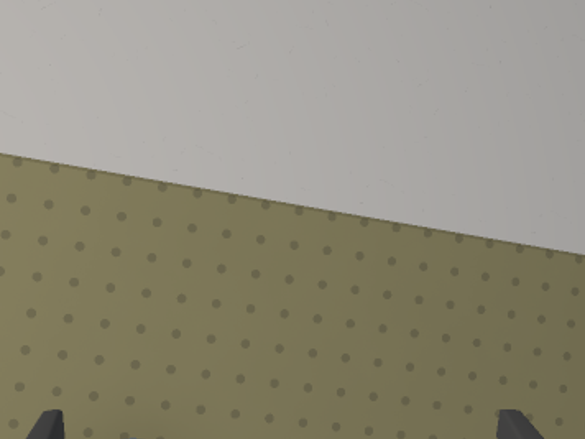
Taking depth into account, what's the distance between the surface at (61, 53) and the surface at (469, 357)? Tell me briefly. It's about 899 millimetres.
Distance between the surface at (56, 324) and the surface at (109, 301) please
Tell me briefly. I get 28 millimetres.
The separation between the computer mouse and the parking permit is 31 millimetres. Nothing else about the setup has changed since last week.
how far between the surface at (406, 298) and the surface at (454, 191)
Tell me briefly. About 898 millimetres apart.
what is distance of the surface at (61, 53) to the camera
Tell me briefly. Close to 1184 millimetres.
